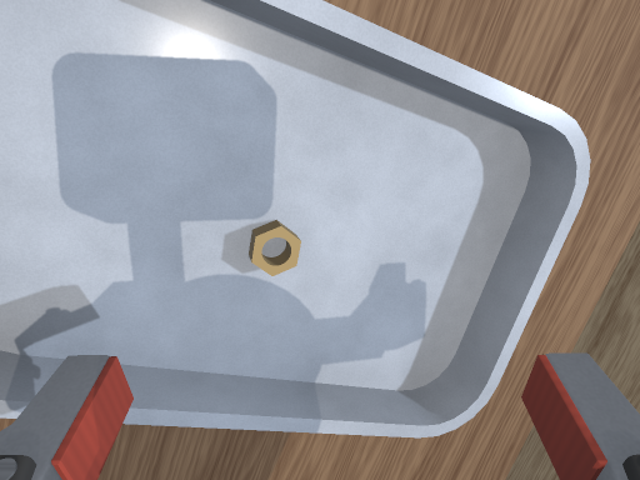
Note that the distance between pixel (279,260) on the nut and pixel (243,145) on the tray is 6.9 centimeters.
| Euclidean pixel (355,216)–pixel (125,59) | 14.9 centimeters. |
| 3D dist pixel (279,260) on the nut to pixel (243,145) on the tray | 6.9 centimeters. |
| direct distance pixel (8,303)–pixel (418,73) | 24.5 centimeters. |
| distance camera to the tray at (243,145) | 22.7 centimeters. |
